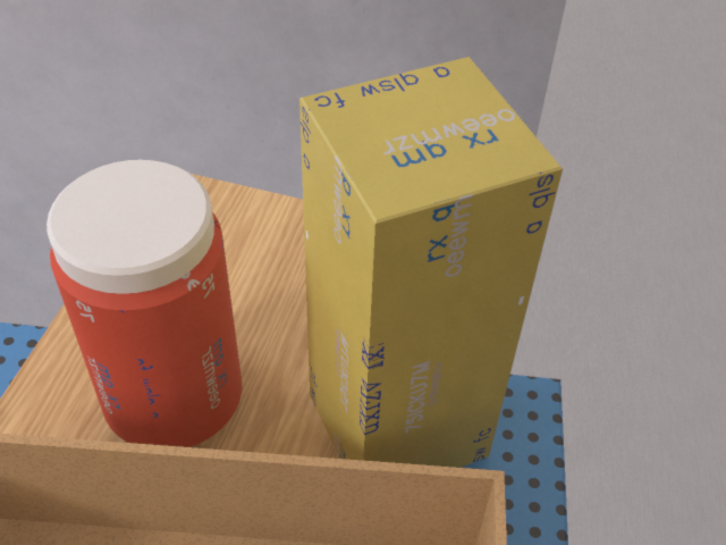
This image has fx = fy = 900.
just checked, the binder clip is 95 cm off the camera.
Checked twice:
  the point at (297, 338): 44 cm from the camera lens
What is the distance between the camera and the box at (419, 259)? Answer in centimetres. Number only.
27.4
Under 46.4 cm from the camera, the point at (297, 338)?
yes
